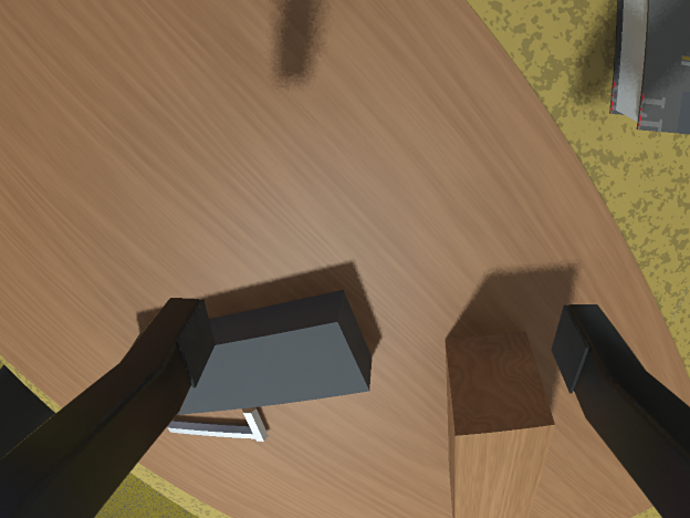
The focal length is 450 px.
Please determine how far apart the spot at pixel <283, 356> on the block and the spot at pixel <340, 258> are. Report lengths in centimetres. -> 4.5
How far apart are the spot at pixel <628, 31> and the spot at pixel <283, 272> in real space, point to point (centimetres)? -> 15.4
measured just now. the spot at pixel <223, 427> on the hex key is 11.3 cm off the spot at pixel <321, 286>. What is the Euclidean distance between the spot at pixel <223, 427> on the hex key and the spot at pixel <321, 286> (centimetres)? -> 11.3
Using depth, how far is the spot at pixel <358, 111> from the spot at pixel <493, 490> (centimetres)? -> 15.7
